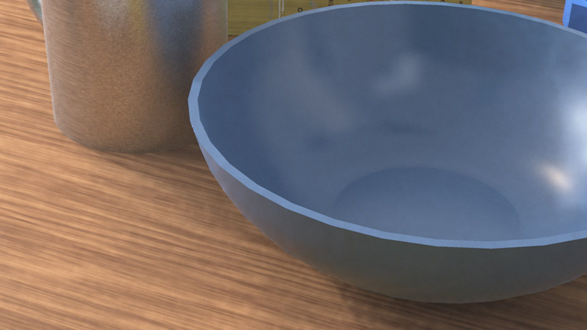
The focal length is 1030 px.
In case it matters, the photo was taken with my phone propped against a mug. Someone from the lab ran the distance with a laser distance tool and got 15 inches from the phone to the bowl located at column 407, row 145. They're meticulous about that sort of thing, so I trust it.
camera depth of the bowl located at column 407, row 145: 15 inches.
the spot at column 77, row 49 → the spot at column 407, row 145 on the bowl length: 5 inches.
